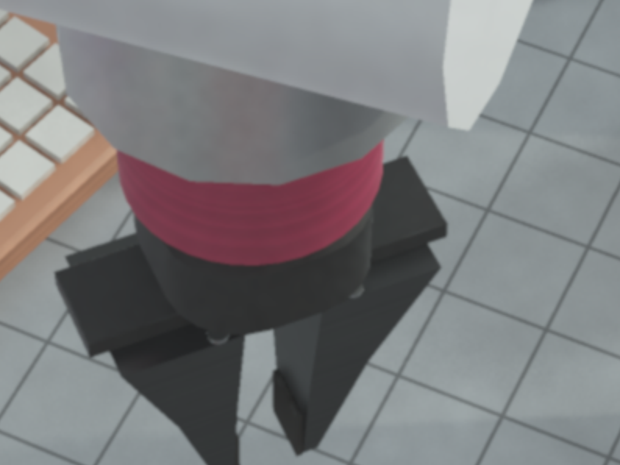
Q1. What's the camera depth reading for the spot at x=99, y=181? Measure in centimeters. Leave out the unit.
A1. 83.5

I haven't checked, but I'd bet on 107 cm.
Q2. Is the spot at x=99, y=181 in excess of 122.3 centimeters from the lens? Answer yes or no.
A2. No.

